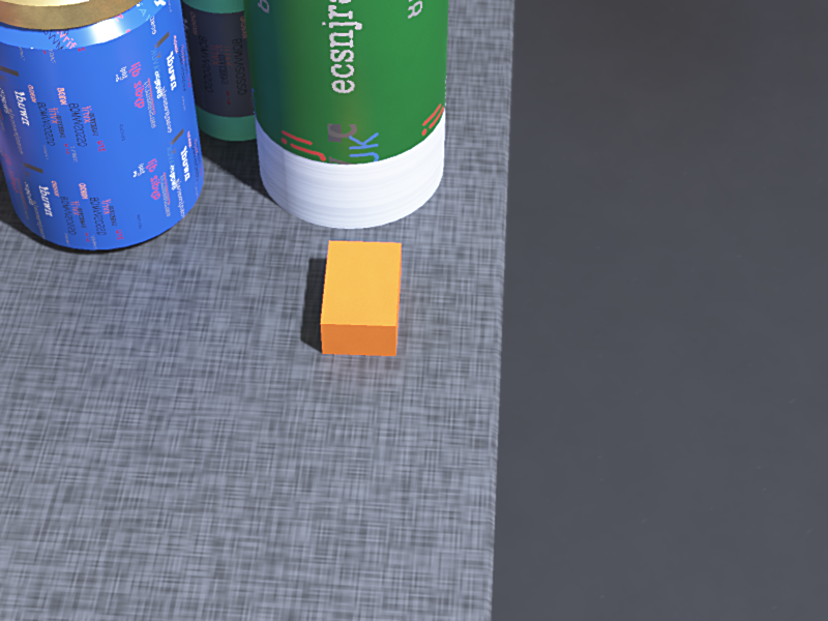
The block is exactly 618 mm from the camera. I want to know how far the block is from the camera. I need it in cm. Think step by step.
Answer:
Depth ~ 61.8 cm (given)
So the depth is 61.8 cm.
